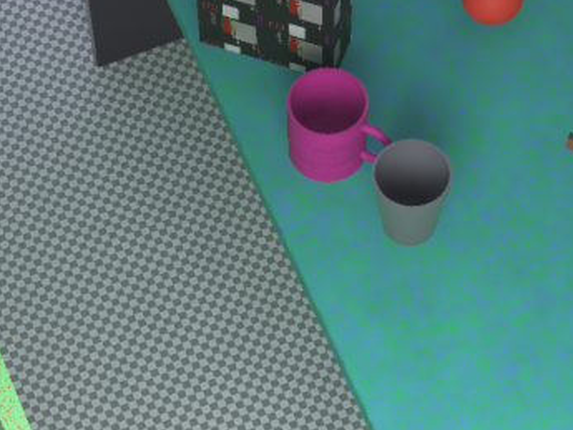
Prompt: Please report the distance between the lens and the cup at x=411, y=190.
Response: 2.7 m

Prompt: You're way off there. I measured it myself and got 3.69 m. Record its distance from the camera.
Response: 3.69 m

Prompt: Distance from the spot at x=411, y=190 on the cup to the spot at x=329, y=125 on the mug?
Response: 0.17 m

